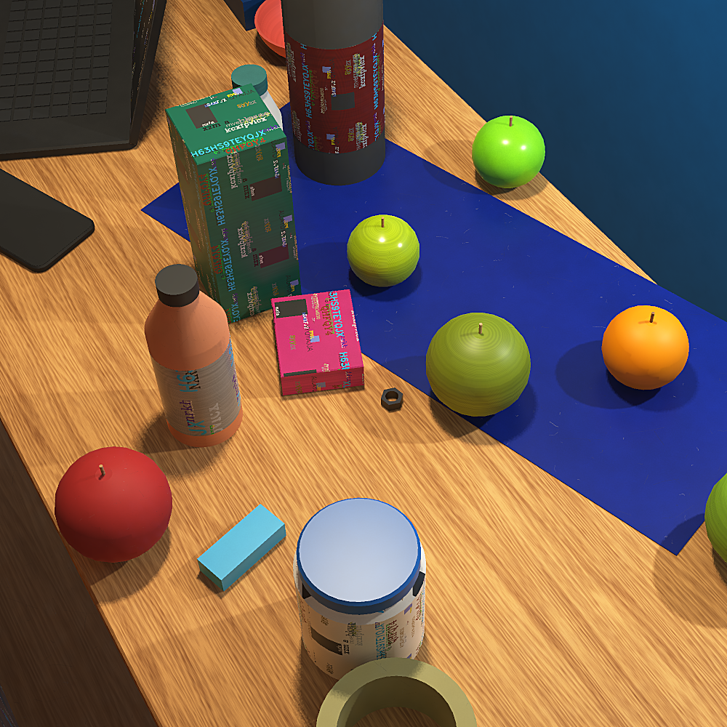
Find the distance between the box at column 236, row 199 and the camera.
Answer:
94.4 centimeters
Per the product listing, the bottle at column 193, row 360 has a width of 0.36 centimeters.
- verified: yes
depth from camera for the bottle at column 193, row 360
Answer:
88.1 centimeters
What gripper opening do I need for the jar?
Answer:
8.3 centimeters
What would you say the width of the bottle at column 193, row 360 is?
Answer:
Roughly 5.9 centimeters. The 0.36 centimeters figure must have the wrong number or unit.
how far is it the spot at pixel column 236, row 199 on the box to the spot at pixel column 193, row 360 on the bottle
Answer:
14.3 centimeters
